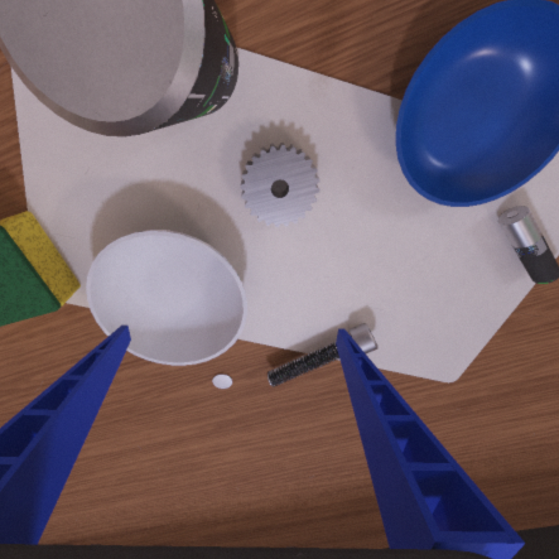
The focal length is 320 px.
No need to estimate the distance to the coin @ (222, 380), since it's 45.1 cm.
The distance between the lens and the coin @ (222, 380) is 45.1 cm.
